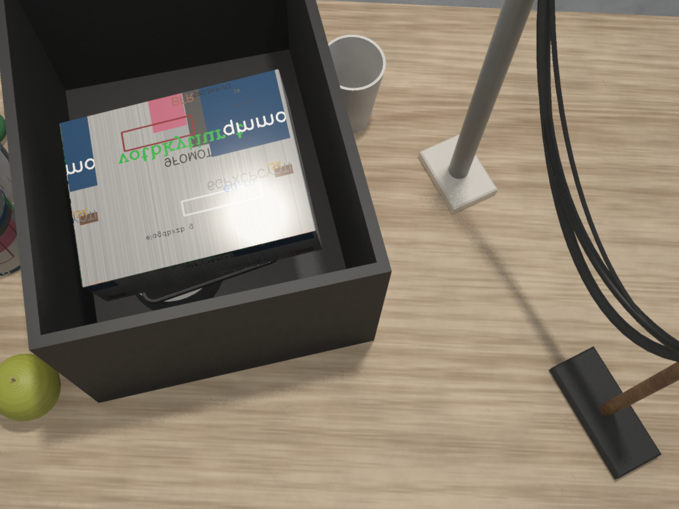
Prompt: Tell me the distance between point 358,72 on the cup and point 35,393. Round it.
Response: A string stretched from point 358,72 on the cup to point 35,393 would measure 50 centimeters.

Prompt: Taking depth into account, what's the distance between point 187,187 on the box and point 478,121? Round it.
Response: The distance from point 187,187 on the box to point 478,121 is 30 centimeters.

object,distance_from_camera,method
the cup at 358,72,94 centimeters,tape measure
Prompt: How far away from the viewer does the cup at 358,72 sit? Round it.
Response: Along the camera's viewing axis, the cup at 358,72 is 94 centimeters out.

